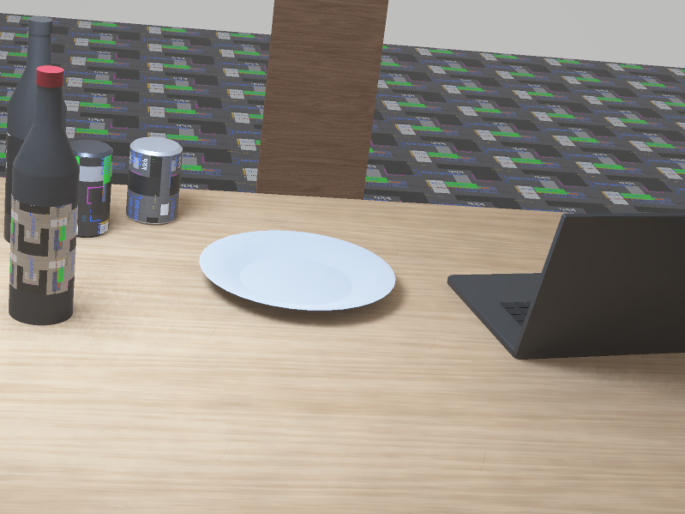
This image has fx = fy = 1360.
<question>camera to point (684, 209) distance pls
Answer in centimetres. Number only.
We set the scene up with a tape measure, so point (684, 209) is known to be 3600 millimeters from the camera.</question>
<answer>360</answer>
